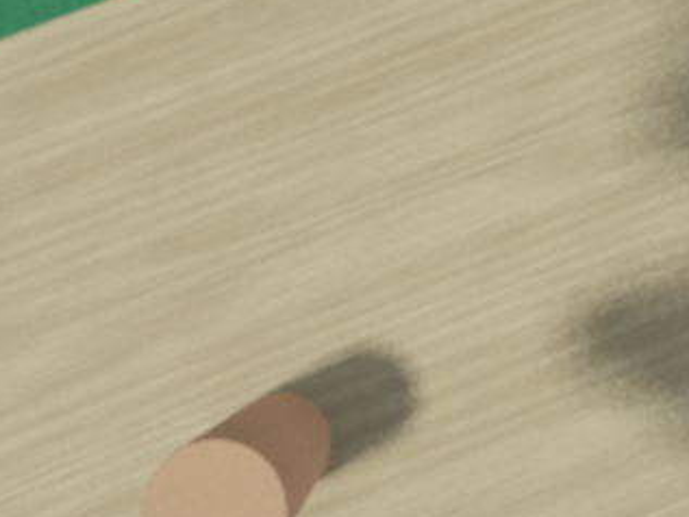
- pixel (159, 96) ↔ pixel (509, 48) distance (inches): 4.7
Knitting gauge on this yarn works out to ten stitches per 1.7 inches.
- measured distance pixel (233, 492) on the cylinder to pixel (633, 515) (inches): 5.5
